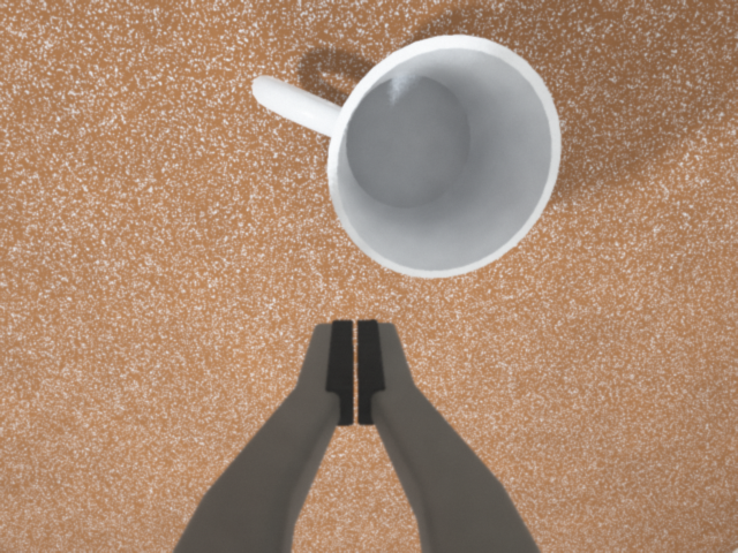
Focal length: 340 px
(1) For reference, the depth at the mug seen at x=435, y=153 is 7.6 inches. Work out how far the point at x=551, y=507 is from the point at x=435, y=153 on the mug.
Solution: 15.1 inches.
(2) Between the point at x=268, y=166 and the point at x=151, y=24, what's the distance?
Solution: 3.2 inches.
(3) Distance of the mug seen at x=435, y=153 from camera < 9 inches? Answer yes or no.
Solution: Yes.
